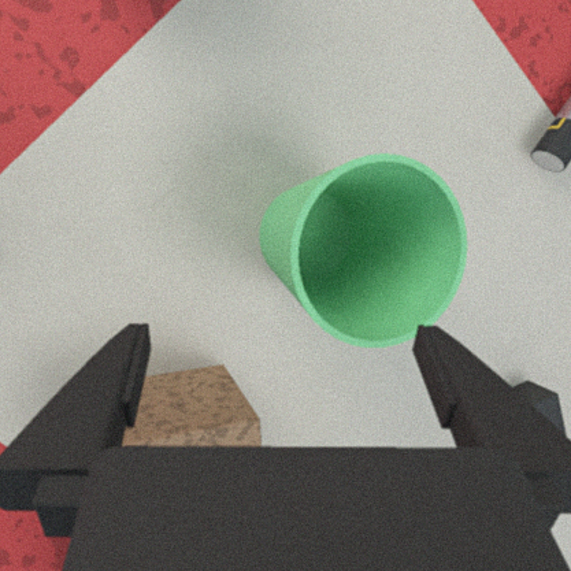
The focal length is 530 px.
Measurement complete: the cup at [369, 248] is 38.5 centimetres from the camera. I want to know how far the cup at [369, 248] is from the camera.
38.5 centimetres.
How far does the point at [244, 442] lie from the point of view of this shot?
About 30.3 centimetres.
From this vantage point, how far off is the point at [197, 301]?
About 38.2 centimetres.
